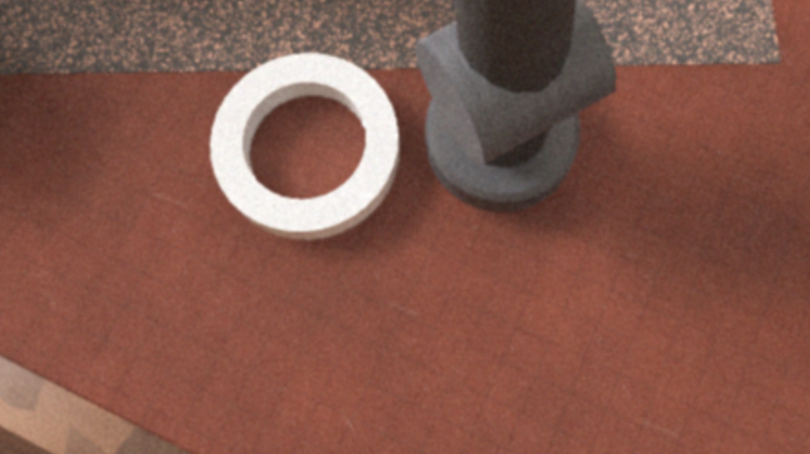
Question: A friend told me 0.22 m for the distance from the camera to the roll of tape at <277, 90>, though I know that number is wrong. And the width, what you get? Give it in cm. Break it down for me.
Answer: Depth ~ 55.8 cm
Endpoints: (223, 188), (390, 104)
Apparent span = sqrt((390 - 223)**2 + (188 - 104)**2) = 187 px
Focal length ~ 920 px
True span = depth * apparent span / focal length = 55.8 * 187 / 920 = 11.3 cm
